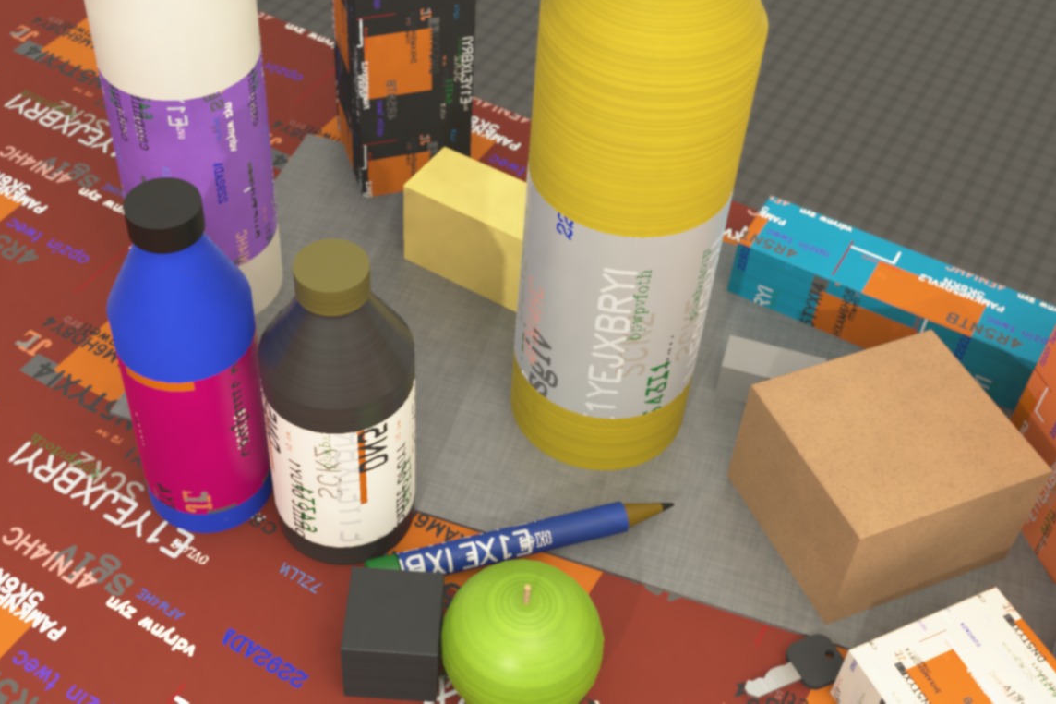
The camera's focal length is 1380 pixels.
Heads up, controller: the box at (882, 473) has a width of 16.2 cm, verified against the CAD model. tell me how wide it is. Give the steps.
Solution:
Real size = 16.2 cm (from the question)
So the width is 16.2 cm.
